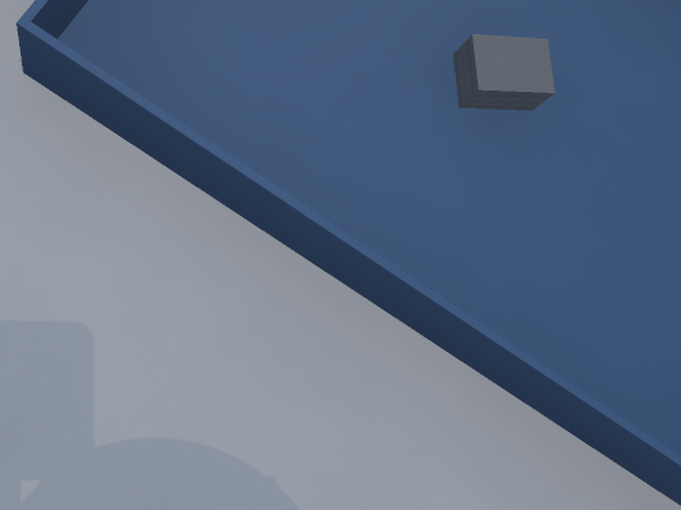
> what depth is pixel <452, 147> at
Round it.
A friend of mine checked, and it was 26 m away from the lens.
About 26 cm, going by the photo. Is 26 m a typo?
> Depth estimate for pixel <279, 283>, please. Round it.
Approx. 24 cm.
